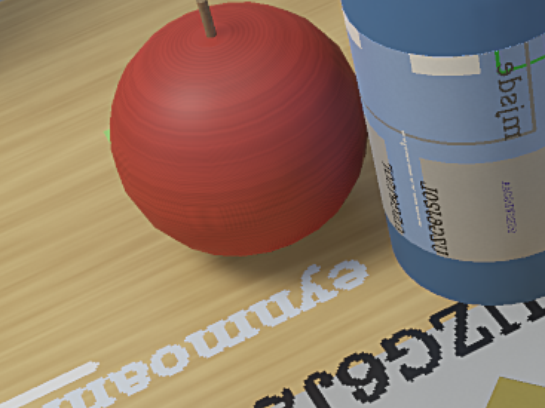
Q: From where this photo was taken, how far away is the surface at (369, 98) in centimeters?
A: Around 29.9 centimetres
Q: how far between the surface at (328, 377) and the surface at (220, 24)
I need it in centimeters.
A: Around 8.6 centimetres
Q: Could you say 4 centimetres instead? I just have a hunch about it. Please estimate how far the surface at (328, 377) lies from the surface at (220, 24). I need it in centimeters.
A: Around 8.6 centimetres
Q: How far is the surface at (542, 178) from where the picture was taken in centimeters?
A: Around 29.6 centimetres
